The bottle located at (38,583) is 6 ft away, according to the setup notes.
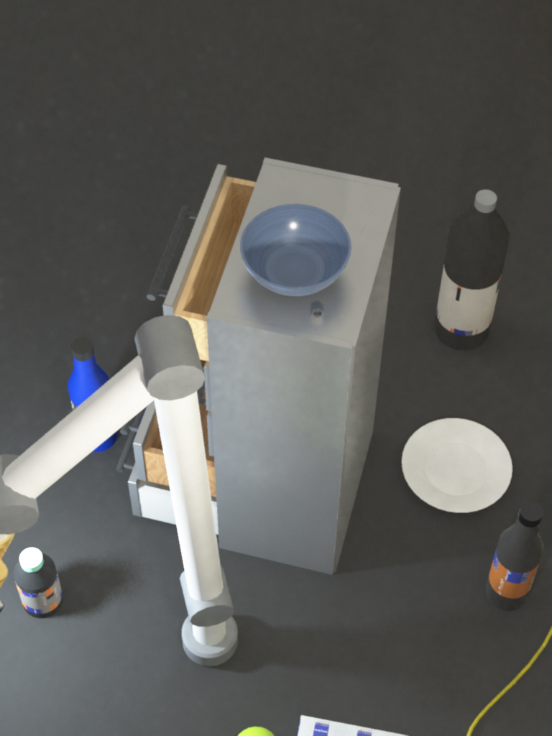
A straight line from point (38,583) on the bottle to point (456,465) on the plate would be 2 ft long.
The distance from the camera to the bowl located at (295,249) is 5 ft.
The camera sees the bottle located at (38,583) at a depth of 6 ft.
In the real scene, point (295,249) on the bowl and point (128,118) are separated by 3 ft, point to point.
